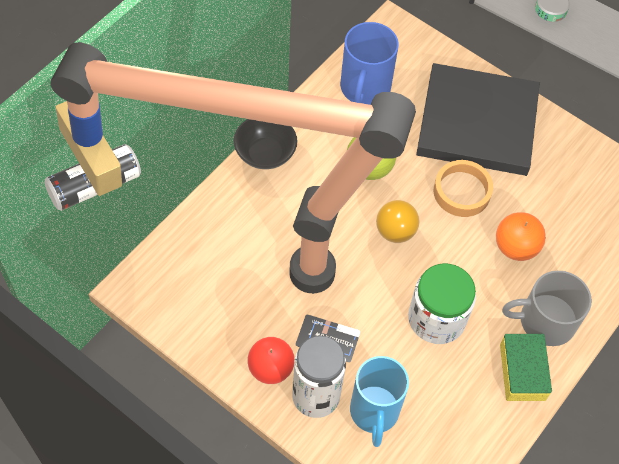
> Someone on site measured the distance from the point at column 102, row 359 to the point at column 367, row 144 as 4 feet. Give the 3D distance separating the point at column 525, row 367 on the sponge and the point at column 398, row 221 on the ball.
0.9 feet.
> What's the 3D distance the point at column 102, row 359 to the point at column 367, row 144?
4 feet.
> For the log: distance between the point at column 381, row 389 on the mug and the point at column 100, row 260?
2.6 feet.
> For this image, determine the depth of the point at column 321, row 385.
4.6 feet.
